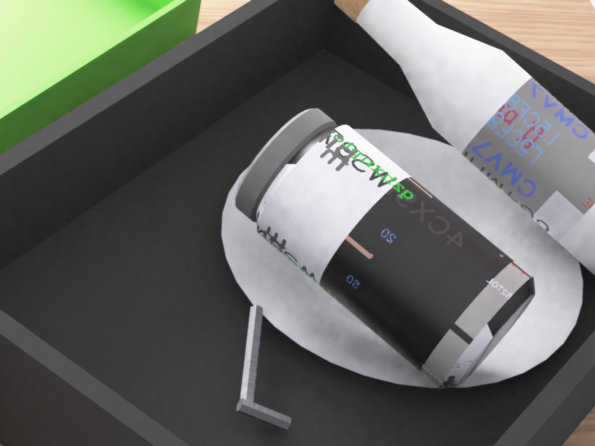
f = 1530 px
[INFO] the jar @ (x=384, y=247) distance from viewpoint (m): 0.761
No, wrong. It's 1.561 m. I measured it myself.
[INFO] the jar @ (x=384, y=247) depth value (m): 1.561
